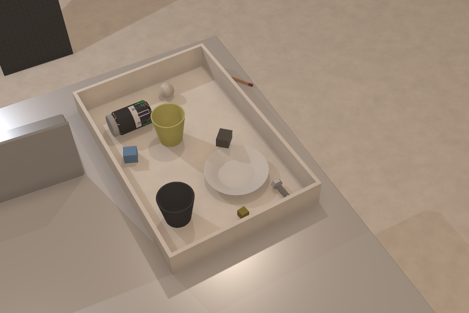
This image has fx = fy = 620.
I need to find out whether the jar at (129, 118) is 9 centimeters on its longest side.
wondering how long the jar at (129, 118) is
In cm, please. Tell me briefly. My estimate is 12 centimeters.
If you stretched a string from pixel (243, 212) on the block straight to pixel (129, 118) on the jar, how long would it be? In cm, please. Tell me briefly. approx 41 centimeters
